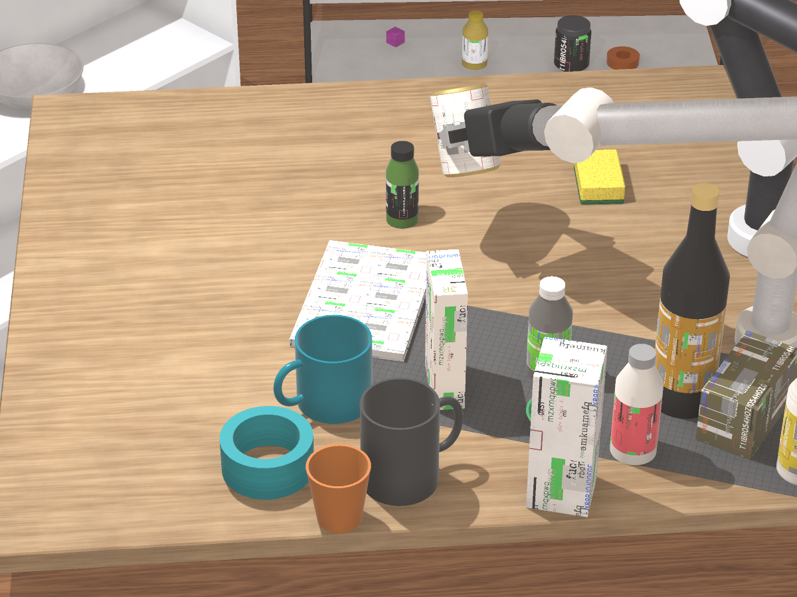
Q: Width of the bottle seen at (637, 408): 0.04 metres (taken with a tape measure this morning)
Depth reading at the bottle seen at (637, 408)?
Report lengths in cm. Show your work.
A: Physical size = 4.0 cm (as stated)
Edges: (613, 402), (661, 406)
Size in pixels = sqrt((661 - 613)^2 + (406 - 402)^2) = 48 px
Focal length ≈ 2030 px
Distance from the camera = focal length * physical size / size in pixels = 2030 * 4.0 / 48 = 169.2 cm
